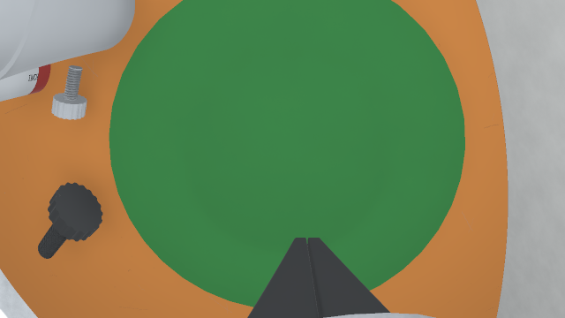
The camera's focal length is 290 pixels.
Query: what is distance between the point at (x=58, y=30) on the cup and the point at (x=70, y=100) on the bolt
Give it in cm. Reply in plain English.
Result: That's roughly 9.3 centimeters.
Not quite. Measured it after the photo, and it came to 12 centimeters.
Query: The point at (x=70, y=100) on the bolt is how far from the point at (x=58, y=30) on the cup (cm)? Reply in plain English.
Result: Straight line: 12 centimeters.
